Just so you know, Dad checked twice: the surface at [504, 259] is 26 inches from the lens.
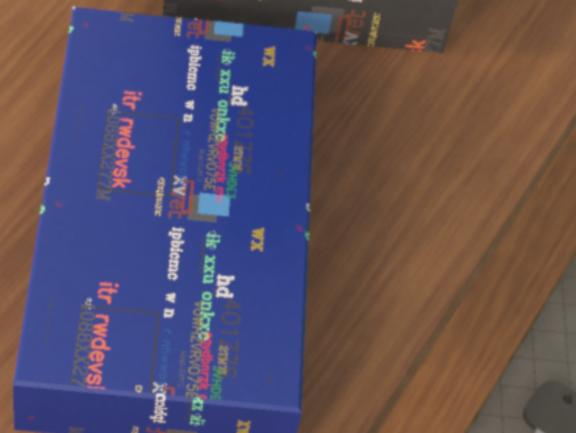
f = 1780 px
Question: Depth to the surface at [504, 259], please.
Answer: 26 inches

